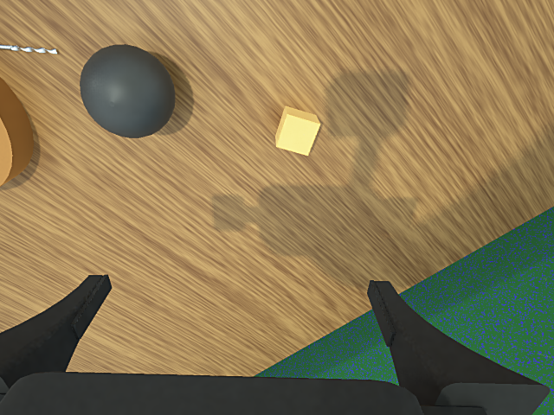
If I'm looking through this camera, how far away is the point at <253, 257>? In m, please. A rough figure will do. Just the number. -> 0.3
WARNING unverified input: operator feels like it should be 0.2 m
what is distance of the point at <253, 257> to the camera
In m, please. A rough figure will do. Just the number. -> 0.3
